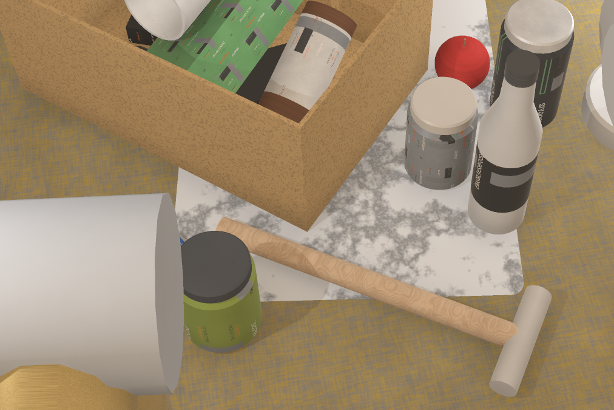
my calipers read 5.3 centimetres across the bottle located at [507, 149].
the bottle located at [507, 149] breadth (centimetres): 5.3
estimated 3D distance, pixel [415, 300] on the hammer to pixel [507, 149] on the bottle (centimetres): 15.7
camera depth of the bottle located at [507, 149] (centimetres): 92.4
